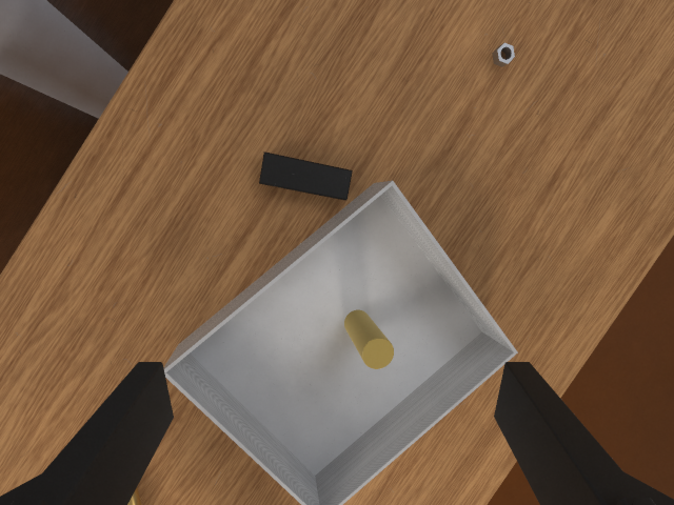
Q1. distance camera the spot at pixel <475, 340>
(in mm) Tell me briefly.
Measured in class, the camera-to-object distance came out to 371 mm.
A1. I'll go with the given 371 mm.

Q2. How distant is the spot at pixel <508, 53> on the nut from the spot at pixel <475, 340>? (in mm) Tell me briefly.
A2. 277 mm

